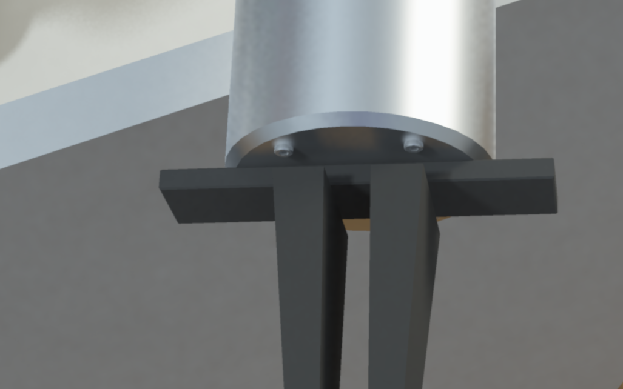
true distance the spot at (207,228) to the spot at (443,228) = 15.2 cm
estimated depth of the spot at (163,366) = 89.8 cm
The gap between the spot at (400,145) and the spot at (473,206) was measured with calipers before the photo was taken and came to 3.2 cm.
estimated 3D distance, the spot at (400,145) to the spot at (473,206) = 3.2 cm
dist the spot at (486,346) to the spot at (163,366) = 28 cm
